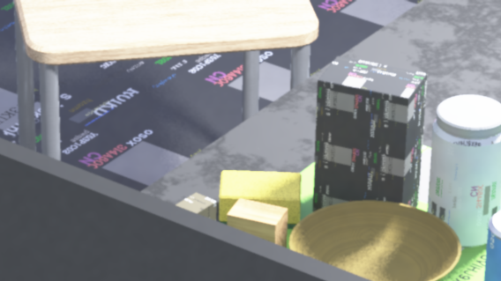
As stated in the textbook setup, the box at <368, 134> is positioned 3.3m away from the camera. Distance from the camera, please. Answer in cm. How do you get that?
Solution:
Depth = 330.0 cm (as stated)
So the depth is 330.0 cm.
